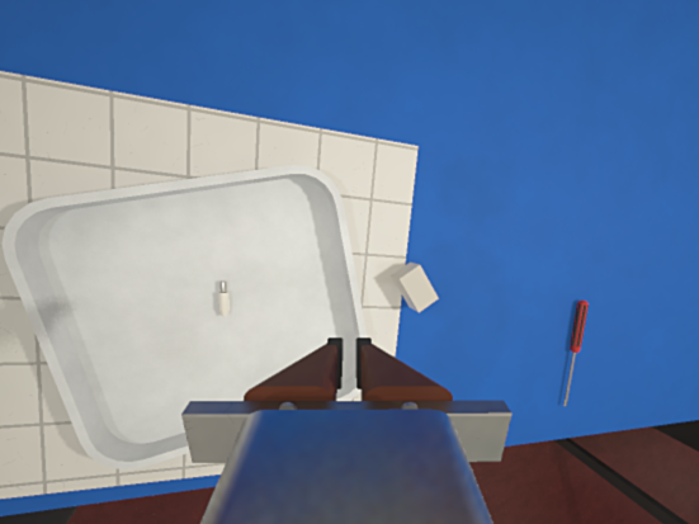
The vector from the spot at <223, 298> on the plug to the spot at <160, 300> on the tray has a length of 2.3 in.
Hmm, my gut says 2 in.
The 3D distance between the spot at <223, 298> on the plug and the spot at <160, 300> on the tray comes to 2.3 in.
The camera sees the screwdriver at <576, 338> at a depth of 16.2 in.
